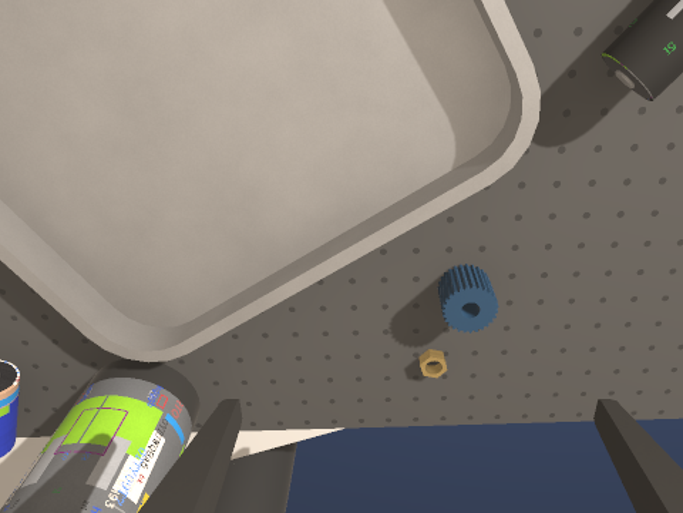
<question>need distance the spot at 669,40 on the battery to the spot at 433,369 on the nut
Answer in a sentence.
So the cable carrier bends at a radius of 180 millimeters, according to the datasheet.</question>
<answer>Going straight from the spot at 669,40 on the battery to the spot at 433,369 on the nut covers 179 millimeters.</answer>
